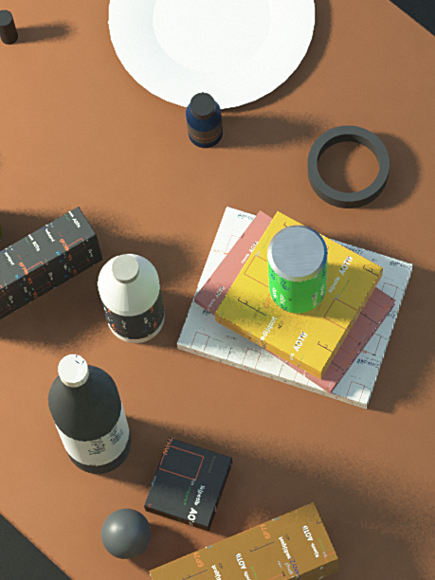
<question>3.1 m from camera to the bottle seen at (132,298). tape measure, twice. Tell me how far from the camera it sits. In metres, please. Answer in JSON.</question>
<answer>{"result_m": 3.1}</answer>
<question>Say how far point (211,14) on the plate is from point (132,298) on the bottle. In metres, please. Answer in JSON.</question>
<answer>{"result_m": 0.57}</answer>
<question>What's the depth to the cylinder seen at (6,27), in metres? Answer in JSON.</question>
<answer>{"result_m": 3.37}</answer>
